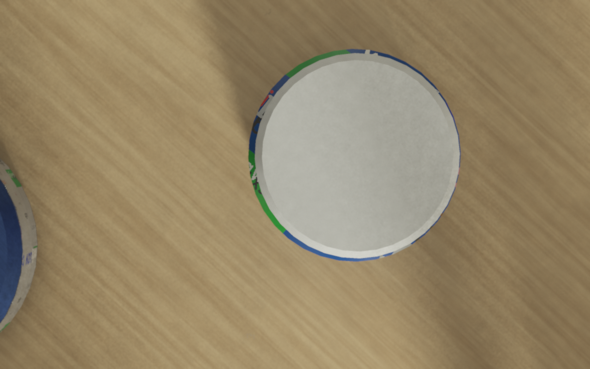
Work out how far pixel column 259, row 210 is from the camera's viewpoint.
0.484m
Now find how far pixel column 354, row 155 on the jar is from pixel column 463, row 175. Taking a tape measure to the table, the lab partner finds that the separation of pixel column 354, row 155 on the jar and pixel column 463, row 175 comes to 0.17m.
0.17m
